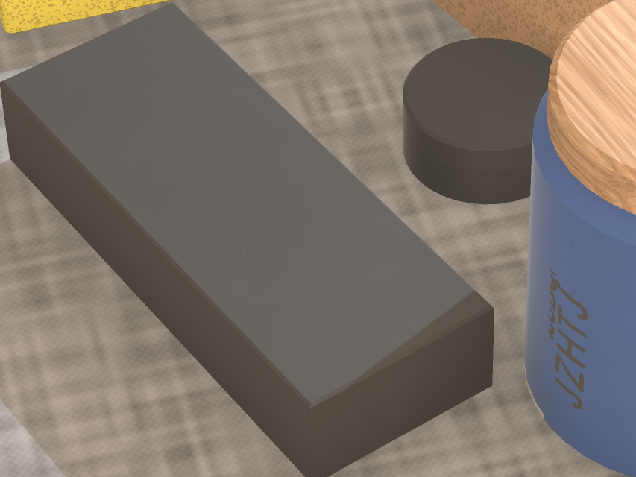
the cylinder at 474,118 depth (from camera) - 856 millimetres.
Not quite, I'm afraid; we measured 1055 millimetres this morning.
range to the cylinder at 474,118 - 1055 millimetres.
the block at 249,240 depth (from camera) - 997 millimetres.
